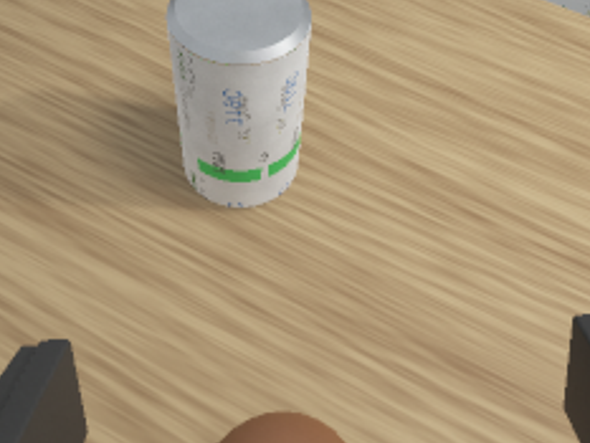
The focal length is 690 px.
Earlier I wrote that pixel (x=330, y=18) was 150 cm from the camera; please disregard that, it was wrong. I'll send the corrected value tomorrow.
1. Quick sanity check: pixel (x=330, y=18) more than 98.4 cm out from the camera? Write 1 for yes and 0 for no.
0
